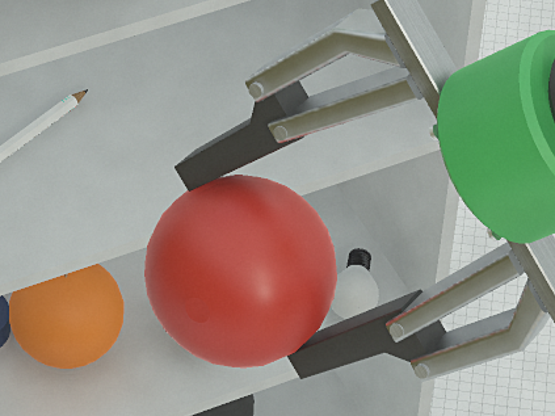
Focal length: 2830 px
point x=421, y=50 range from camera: 83cm
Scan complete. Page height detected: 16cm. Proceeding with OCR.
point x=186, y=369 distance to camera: 200cm
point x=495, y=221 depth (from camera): 81cm
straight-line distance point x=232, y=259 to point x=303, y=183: 100cm
